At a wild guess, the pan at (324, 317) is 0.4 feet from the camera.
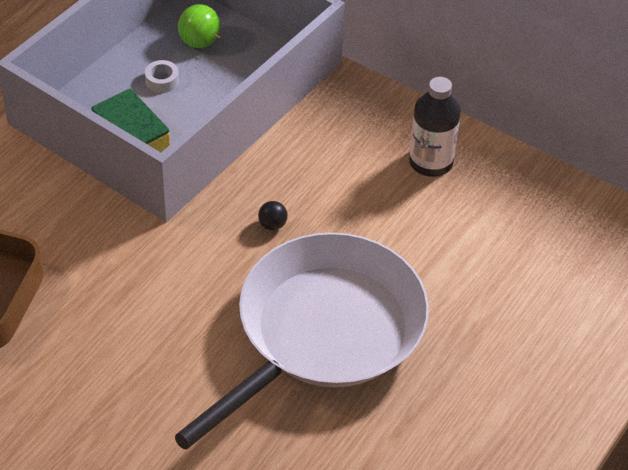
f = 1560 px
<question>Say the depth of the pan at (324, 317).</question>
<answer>Around 6.6 feet</answer>
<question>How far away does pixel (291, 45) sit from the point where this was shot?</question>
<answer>Around 7.1 feet</answer>
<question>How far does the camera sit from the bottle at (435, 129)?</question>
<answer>Around 6.9 feet</answer>
